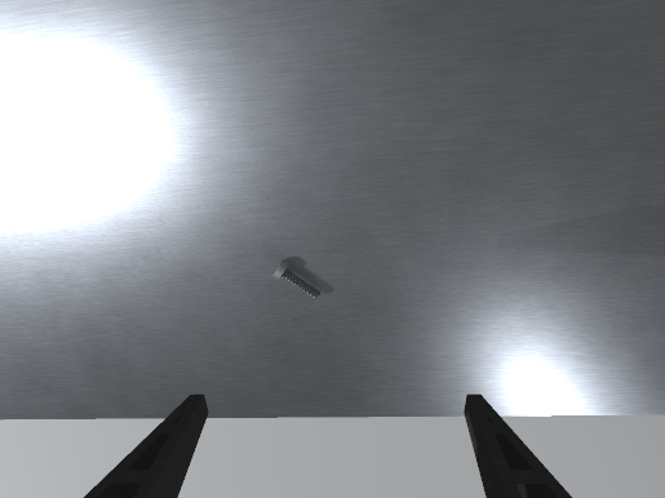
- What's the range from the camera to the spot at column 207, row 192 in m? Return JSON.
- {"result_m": 0.216}
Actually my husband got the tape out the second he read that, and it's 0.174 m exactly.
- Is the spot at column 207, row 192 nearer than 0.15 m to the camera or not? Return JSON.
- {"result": false}
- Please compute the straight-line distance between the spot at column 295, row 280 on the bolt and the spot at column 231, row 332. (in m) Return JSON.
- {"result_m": 0.055}
